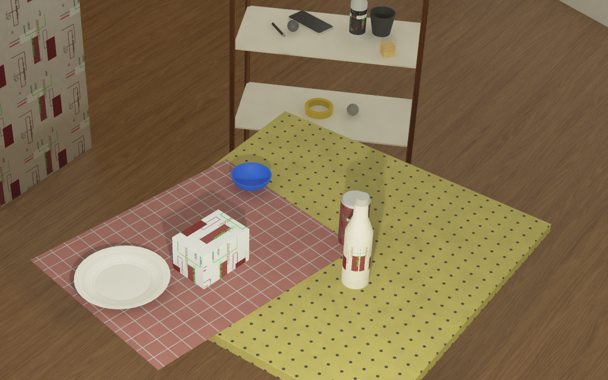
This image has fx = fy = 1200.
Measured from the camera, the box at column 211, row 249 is 2.54 metres away.
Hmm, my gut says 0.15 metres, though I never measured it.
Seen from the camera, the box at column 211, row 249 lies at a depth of 2.54 metres.
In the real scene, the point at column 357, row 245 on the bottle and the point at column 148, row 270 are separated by 0.46 metres, point to point.
